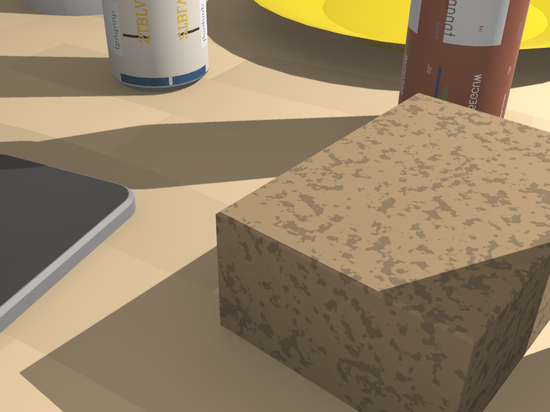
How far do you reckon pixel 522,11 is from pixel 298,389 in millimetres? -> 176 mm.
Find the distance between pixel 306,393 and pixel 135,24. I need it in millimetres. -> 216 mm.
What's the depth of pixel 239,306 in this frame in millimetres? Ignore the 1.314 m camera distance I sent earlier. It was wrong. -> 189 mm.
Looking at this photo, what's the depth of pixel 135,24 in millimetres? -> 325 mm.
